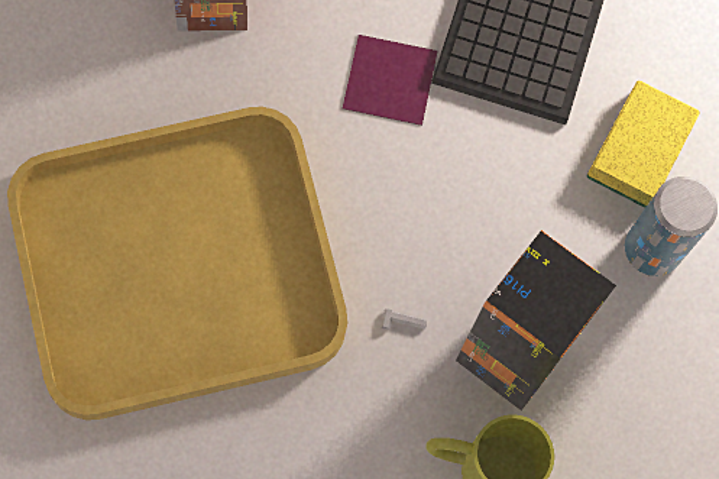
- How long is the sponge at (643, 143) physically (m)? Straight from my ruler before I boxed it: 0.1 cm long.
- About 0.1 meters, going by the photo. Is 0.1 cm a typo?
